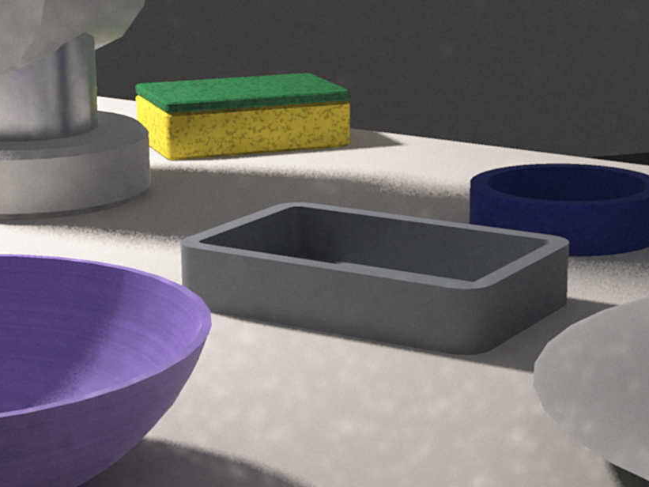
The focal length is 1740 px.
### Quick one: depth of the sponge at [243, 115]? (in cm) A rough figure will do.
101

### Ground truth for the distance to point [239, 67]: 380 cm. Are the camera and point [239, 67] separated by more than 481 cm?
No.

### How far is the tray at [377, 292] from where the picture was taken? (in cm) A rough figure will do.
67

